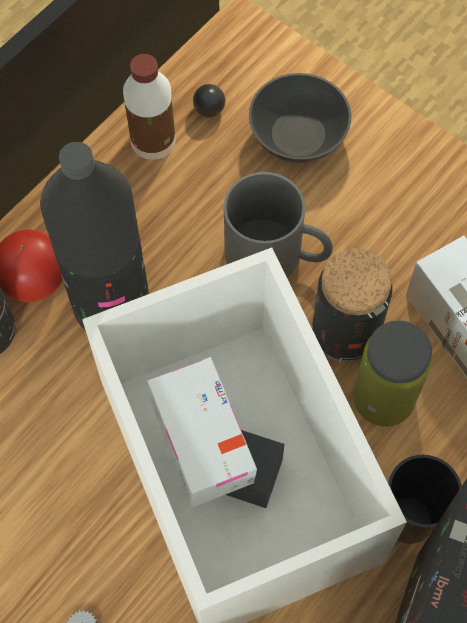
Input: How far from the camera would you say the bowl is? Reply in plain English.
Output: Somewhere near 1400 millimeters.
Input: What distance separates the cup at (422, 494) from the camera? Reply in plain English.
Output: It's 1185 millimeters away.
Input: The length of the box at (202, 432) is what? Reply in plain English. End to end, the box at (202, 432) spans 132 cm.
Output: I think there's been a mix-up: it looks like 132 millimeters, not 132 cm.
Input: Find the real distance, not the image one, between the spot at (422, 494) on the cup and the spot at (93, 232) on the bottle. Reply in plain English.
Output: About 433 millimeters apart.
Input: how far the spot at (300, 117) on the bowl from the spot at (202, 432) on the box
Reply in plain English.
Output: Just about 476 millimeters.
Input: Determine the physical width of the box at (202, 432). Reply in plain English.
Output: My estimate is 72 millimeters.
